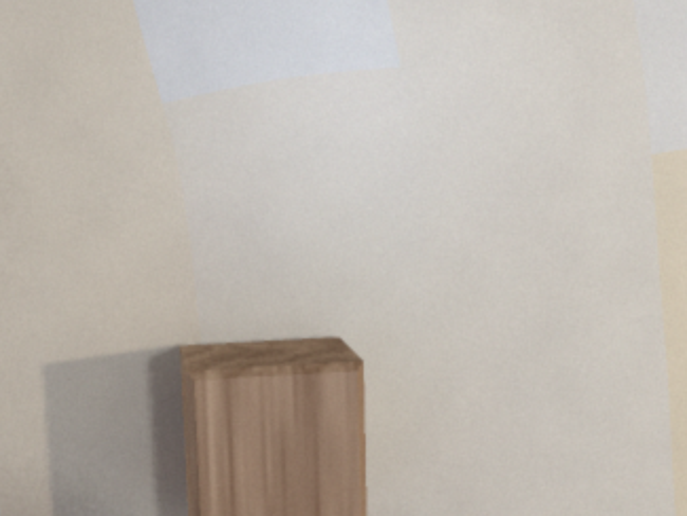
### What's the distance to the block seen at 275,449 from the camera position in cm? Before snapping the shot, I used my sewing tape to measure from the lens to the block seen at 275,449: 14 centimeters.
14 centimeters, as you mentioned.

